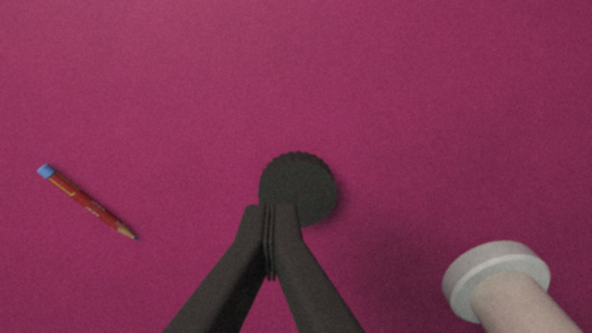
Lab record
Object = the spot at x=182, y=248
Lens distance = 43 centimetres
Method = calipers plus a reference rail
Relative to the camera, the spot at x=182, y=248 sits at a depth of 43 centimetres.
